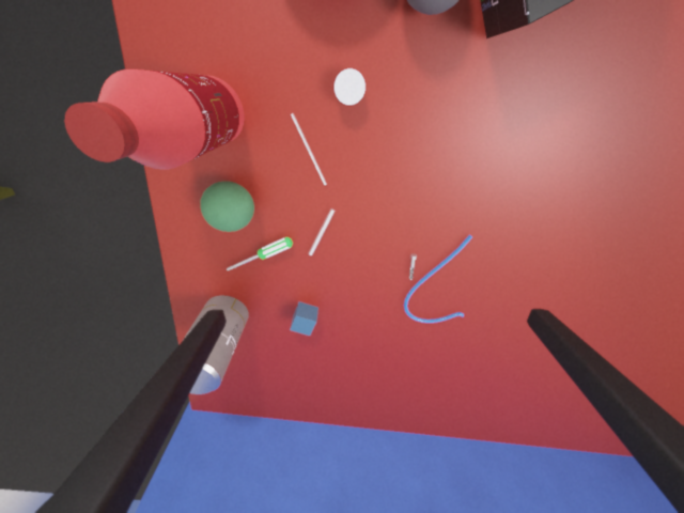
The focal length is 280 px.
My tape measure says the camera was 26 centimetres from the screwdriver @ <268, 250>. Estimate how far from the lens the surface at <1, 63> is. 76 centimetres from the camera.
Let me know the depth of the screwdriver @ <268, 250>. 26 centimetres.
